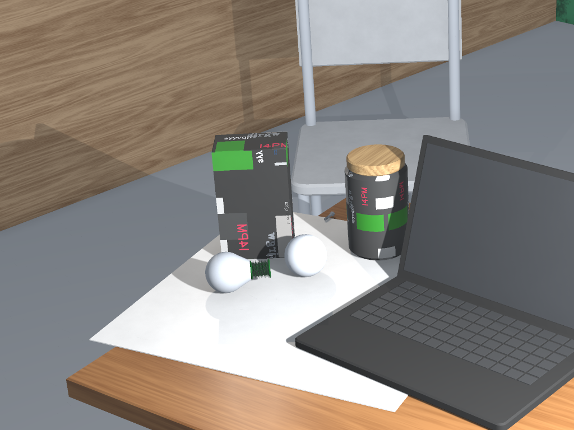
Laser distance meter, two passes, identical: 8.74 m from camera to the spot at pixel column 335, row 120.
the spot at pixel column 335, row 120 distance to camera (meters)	8.74
